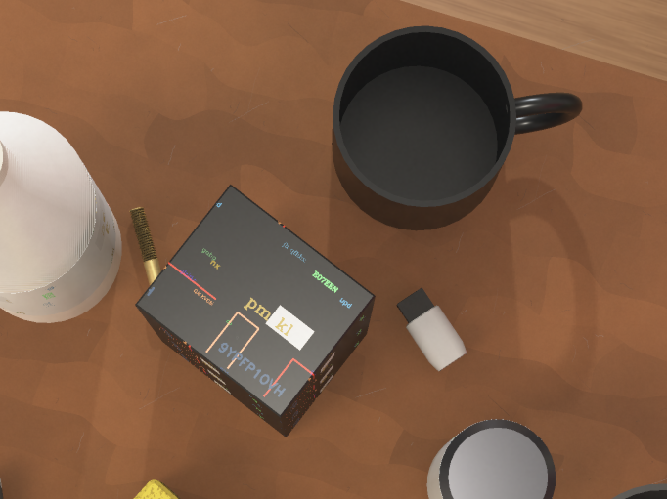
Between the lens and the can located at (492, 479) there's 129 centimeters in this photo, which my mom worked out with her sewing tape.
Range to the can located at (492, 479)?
129 centimeters.
